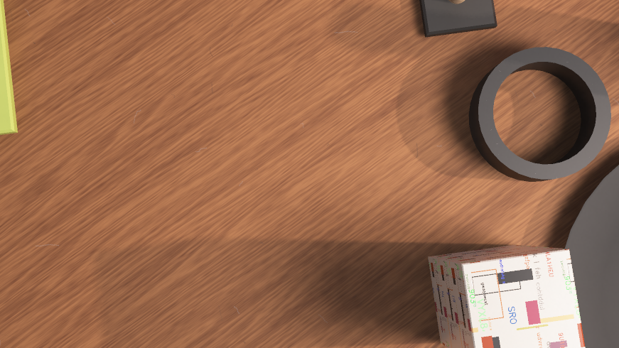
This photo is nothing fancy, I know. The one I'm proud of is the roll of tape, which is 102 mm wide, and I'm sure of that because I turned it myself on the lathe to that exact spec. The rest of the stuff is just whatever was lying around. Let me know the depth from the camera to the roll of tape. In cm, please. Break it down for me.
Actual size = 10.2 cm, as given
Edges: (469, 128), (609, 100)
Size in the image = sqrt((609 - 469)^2 + (128 - 100)^2) = 143 px
Focal length ≈ 1240 px
Distance = focal length * actual size / size in the image = 1240 * 10.2 / 143 = 88.4 cm
